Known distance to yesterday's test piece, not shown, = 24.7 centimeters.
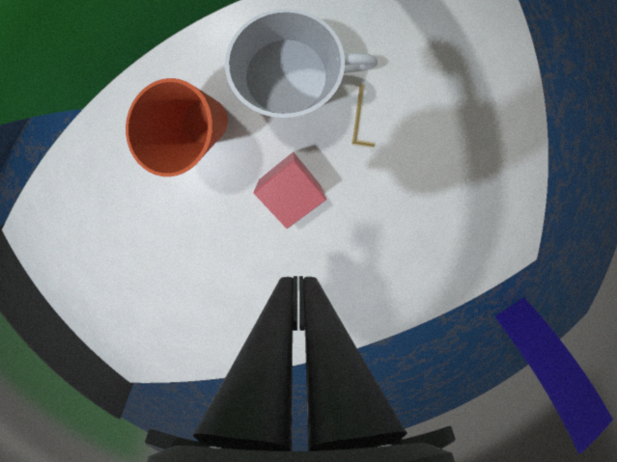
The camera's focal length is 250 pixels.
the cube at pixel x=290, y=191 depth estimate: 22.3 centimeters
